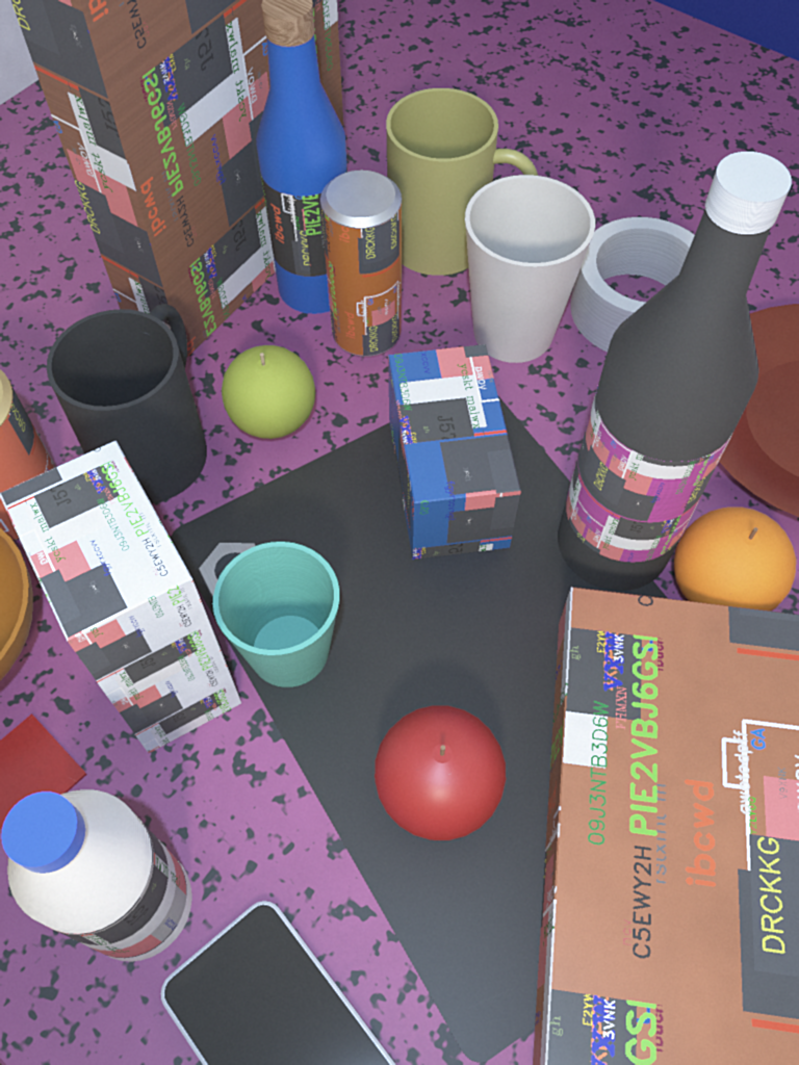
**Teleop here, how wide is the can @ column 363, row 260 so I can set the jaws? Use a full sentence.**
The true width of the can @ column 363, row 260 is 5 cm.

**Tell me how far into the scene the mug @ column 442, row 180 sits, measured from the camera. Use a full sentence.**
The mug @ column 442, row 180 has a depth from the camera of 70 cm.

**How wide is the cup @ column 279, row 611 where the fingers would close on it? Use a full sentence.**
The physical width of the cup @ column 279, row 611 comes out to 7 cm.

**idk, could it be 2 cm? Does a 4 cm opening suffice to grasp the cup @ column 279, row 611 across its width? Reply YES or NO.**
NO.

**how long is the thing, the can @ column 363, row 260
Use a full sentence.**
The overall length of the can @ column 363, row 260 works out to 14 cm.

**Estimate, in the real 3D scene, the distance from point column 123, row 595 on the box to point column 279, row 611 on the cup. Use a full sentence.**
The vector from point column 123, row 595 on the box to point column 279, row 611 on the cup has a length of 18 cm.

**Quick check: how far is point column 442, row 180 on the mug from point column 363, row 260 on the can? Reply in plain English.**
Straight-line distance, point column 442, row 180 on the mug to point column 363, row 260 on the can: 10 cm.

